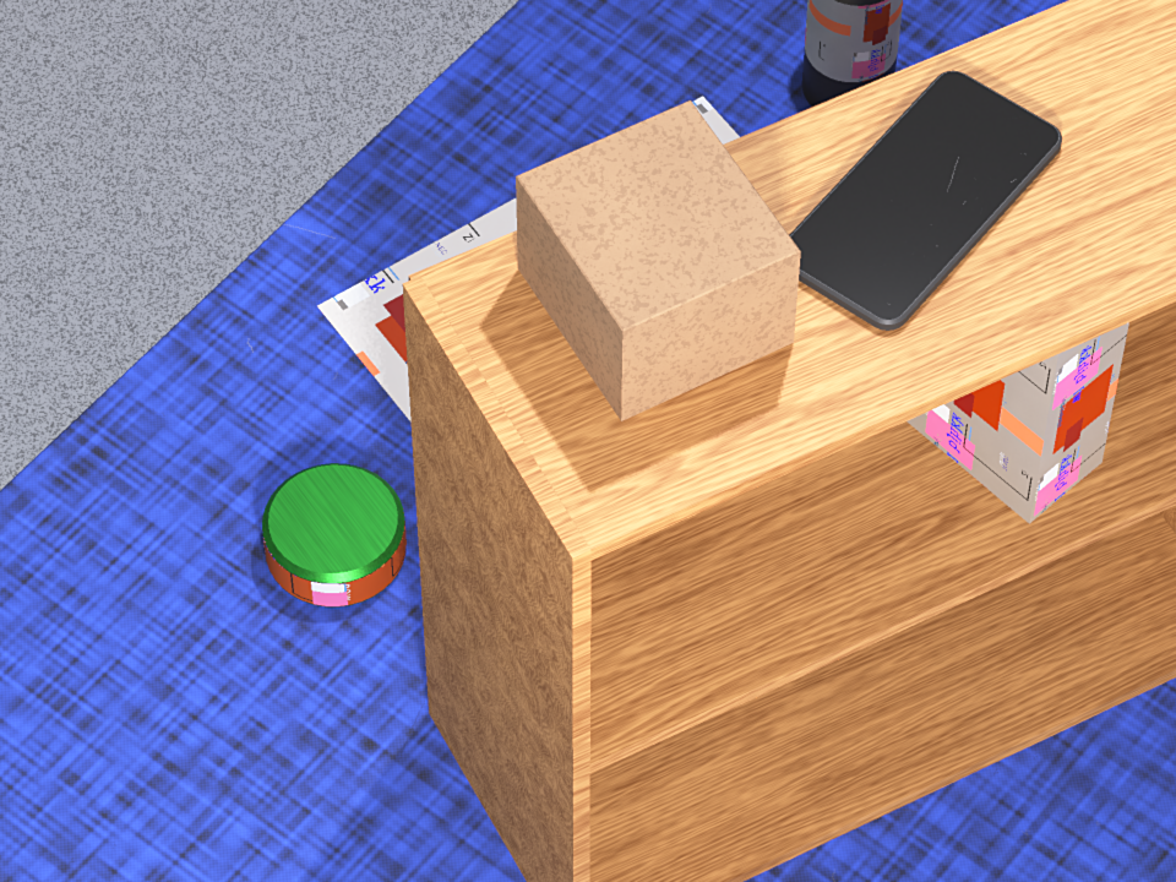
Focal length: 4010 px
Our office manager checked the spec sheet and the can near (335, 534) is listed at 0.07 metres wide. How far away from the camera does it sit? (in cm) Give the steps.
Physical span = 7.0 cm (as stated)
Opposite edges: (263, 544), (404, 526)
Span in pixels = √((404 − 263)² + (544 − 526)²) = 142 px
Distance = focal length × physical span ÷ span in pixels = 4010 × 7.0 ÷ 142 = 197.7 cm
